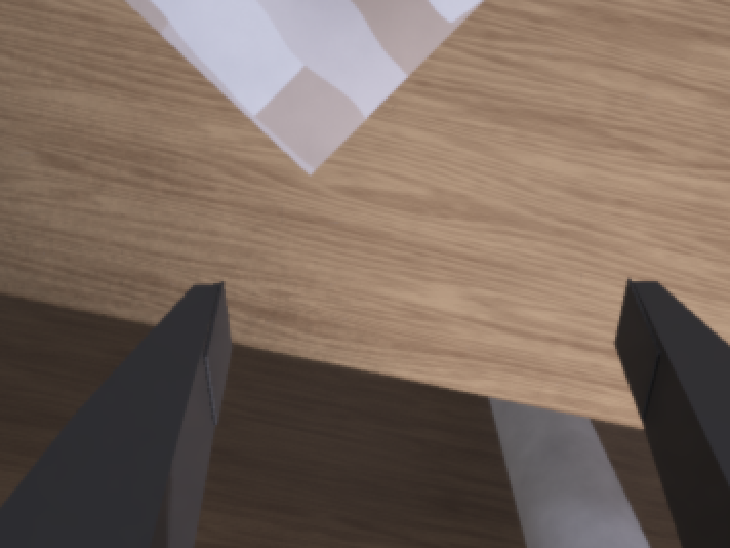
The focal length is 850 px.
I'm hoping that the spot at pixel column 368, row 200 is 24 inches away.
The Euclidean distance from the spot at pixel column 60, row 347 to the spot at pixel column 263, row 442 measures 11 inches.
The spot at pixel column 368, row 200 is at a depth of 18 inches.
